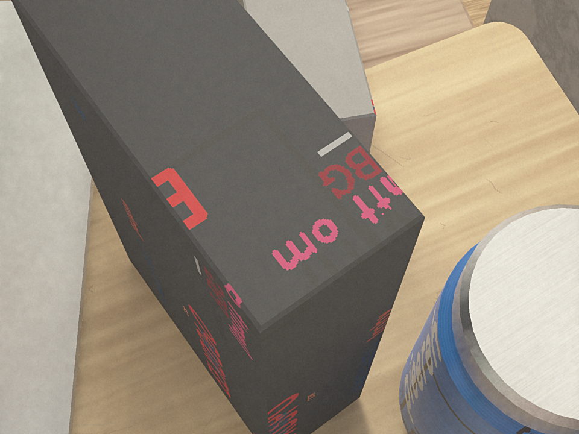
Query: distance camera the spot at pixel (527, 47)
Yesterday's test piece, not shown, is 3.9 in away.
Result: roughly 15.1 in
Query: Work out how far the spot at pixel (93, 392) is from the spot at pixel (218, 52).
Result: roughly 7 in
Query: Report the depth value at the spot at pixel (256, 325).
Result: roughly 6.3 in
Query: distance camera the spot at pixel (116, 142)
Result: roughly 7.1 in
